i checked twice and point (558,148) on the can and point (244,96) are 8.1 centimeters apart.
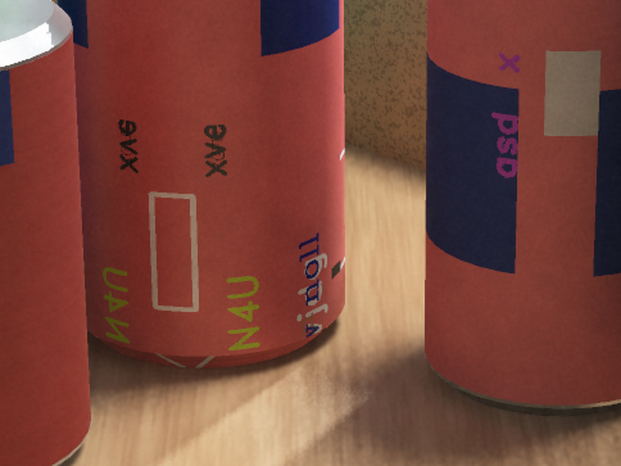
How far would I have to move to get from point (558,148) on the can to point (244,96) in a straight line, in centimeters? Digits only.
8.1
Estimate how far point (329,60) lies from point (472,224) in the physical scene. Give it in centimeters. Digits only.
6
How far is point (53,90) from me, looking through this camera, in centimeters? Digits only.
53.8
